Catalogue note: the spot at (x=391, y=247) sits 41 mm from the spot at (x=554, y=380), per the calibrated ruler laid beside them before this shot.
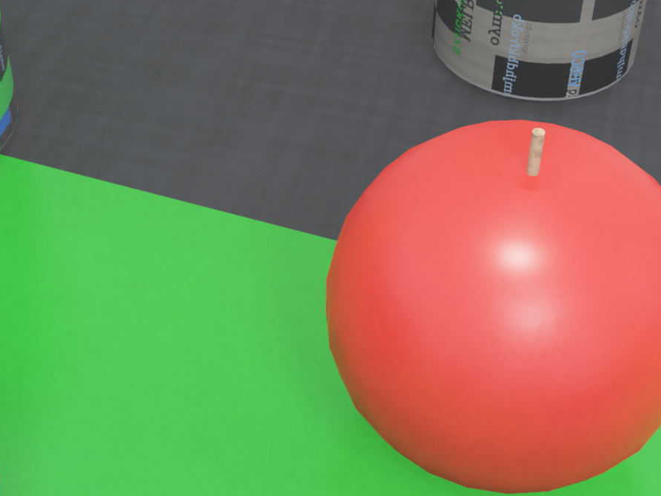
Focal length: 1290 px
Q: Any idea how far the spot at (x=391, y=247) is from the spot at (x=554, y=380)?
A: 41 mm
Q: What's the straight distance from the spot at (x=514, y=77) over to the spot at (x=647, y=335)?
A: about 157 mm
